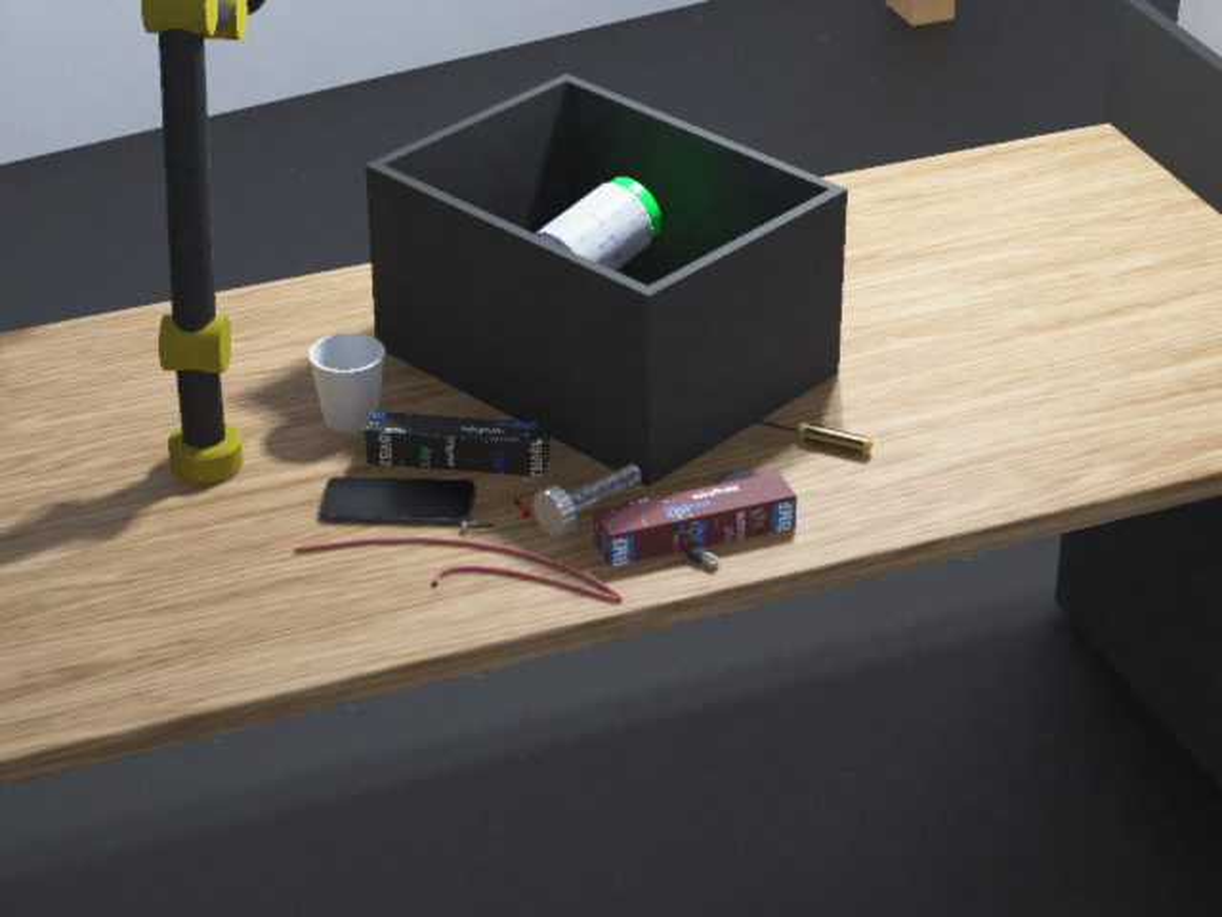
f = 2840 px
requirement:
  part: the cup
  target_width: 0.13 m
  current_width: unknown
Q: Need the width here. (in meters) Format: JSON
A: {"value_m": 0.07}
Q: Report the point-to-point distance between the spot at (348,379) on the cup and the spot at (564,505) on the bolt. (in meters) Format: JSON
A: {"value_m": 0.29}
